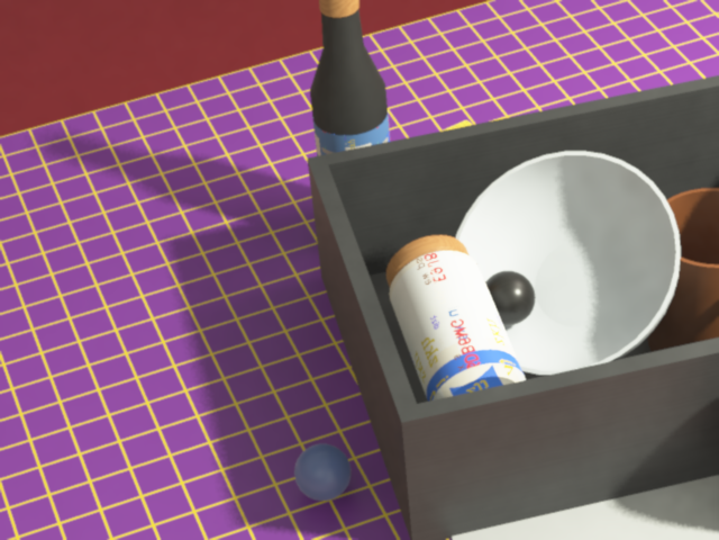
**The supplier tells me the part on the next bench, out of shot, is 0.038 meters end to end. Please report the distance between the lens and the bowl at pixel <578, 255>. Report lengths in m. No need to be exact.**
1.3 meters

